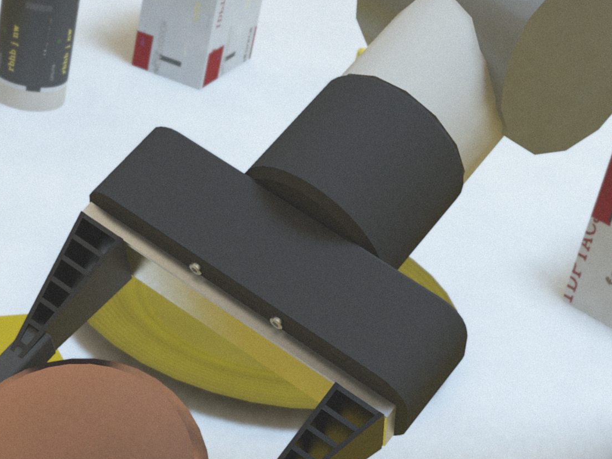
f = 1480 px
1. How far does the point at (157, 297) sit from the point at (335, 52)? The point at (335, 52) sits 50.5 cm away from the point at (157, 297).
It's 50.5 cm.
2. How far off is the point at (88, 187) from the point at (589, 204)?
I get 39.8 cm.
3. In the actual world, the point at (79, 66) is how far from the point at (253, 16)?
Straight line: 15.7 cm.
